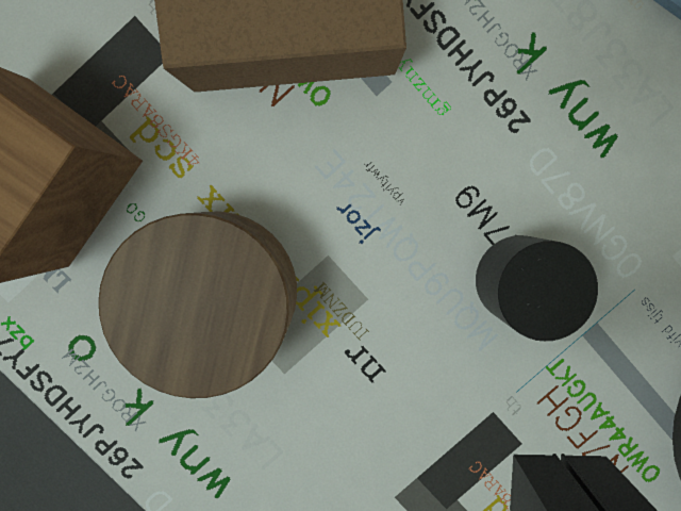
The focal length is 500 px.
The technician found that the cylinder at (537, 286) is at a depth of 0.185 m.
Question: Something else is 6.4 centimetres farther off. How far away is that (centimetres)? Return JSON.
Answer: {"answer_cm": 24.9}

